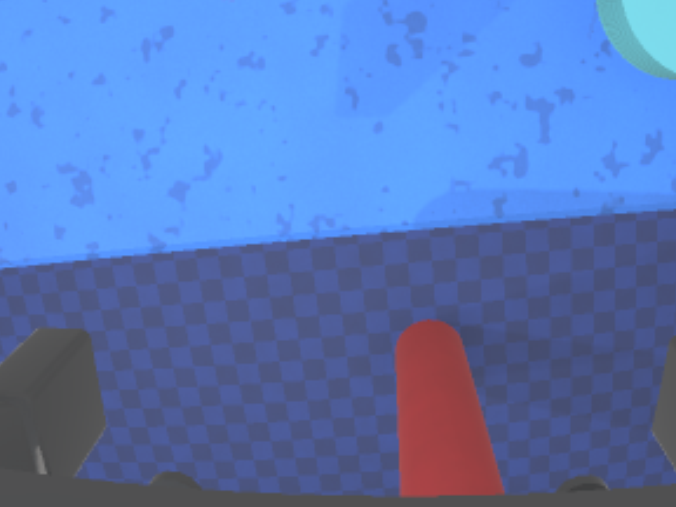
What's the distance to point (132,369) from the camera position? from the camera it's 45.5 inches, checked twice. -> 45.5 inches
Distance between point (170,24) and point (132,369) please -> 42.3 inches
